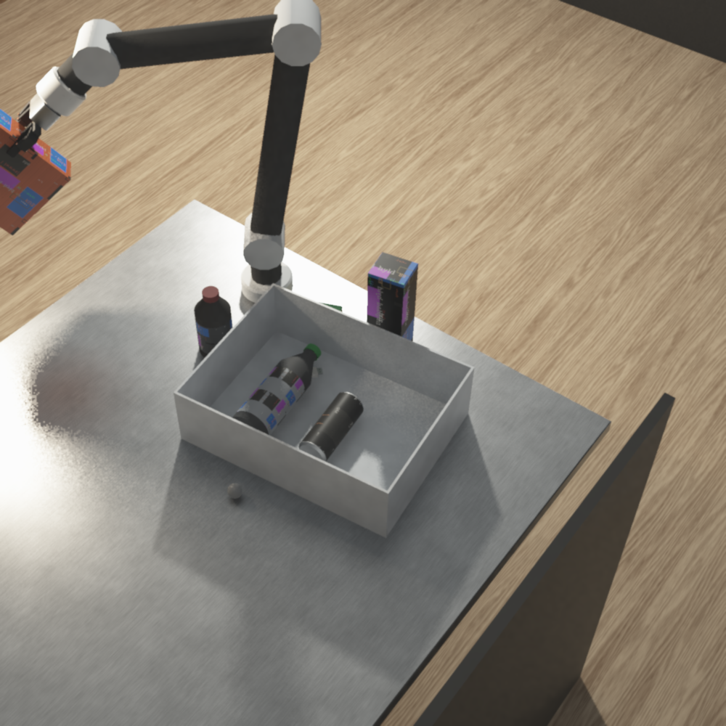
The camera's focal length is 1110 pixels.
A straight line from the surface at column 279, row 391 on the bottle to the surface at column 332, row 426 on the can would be 0.4 feet long.
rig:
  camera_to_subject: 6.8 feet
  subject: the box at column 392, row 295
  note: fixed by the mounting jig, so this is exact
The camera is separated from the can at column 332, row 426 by 6.6 feet.
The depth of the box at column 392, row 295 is 6.8 feet.
